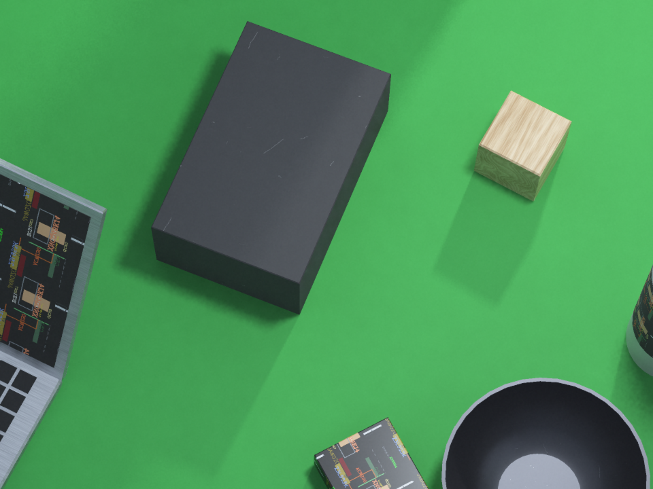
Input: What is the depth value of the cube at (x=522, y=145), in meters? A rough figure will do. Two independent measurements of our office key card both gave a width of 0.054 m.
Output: 1.9
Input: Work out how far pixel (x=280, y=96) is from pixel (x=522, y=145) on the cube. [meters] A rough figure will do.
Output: 0.2
